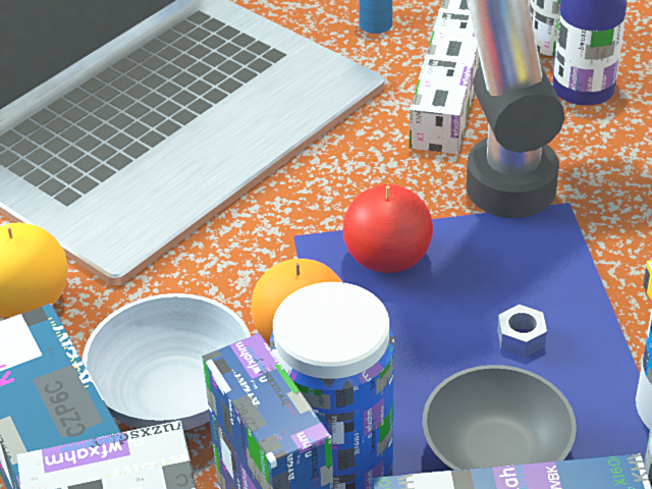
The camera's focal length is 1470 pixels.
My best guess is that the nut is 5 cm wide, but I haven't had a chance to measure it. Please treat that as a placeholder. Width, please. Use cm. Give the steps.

Depth: about 105.2 cm
Endpoints: (498, 331), (546, 331)
Apparent size = 546 - 498 = 48 px
Real size = depth * apparent size / focal length = 105.2 * 48 / 1470 = 3.4 cm
